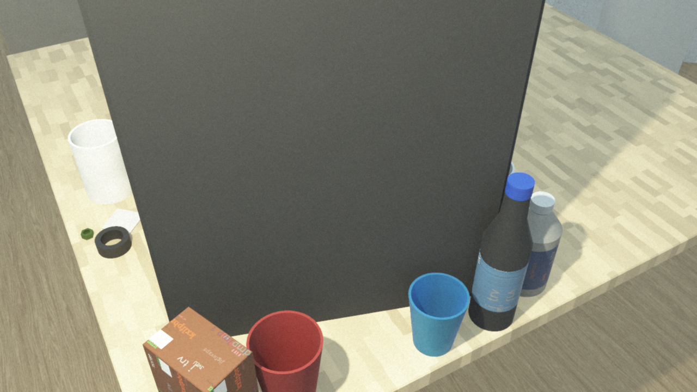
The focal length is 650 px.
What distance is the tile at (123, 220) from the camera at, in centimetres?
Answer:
100.3 centimetres
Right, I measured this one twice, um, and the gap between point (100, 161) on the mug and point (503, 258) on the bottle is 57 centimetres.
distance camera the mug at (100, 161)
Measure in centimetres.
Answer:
91.4 centimetres
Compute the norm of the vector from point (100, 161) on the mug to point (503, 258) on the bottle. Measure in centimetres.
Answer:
57 centimetres
